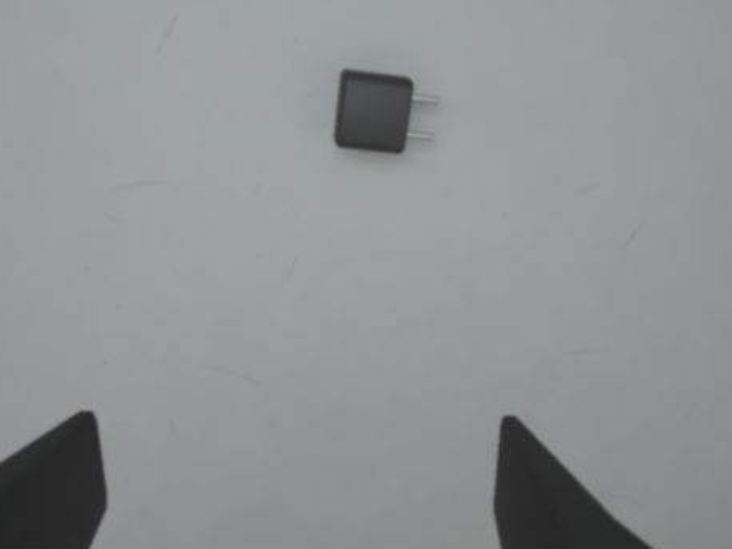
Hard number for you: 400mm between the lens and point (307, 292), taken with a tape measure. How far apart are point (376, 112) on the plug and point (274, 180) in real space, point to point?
About 70mm.
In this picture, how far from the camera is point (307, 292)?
400mm.
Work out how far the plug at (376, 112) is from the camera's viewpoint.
About 344mm.
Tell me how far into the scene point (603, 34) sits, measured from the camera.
About 368mm.
